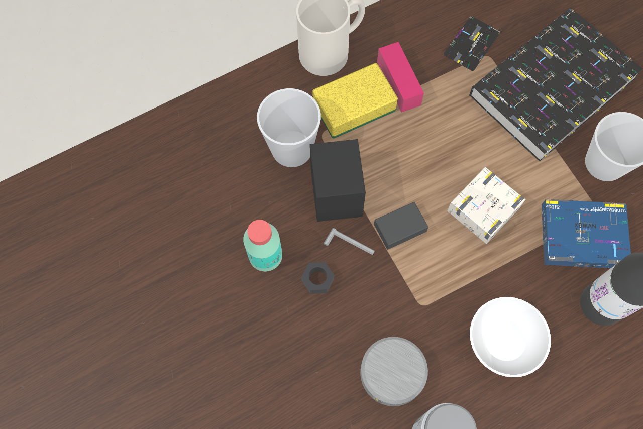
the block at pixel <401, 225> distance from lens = 1.01 m
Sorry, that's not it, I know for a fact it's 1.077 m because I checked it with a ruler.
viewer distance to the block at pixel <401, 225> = 1.077 m
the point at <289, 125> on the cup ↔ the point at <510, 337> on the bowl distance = 0.458 m
